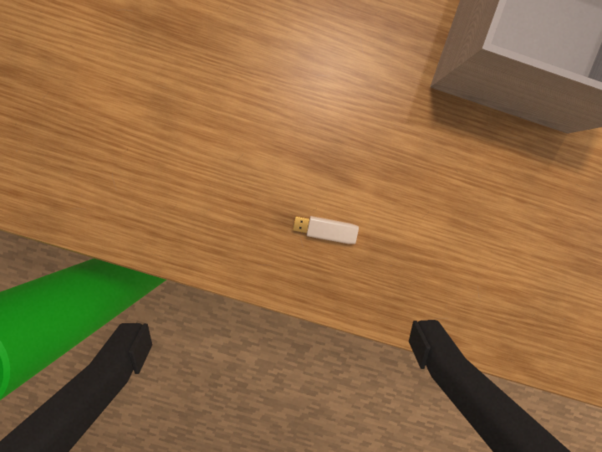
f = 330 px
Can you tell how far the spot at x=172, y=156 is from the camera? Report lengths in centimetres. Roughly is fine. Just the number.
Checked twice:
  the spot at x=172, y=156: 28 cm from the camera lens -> 28
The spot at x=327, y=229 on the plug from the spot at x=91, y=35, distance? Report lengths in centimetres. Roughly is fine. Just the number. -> 25
